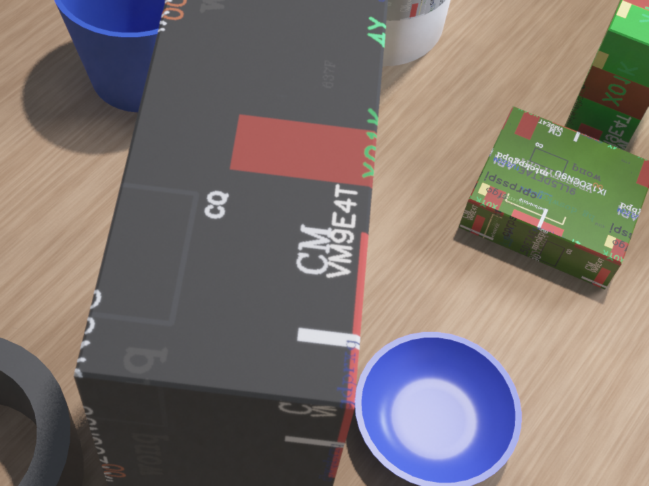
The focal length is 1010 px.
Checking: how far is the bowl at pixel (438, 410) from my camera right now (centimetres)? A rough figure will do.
51
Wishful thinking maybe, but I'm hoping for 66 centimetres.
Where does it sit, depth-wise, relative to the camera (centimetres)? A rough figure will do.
51
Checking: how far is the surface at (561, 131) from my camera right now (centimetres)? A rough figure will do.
57
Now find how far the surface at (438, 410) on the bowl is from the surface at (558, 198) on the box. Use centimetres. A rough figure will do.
14
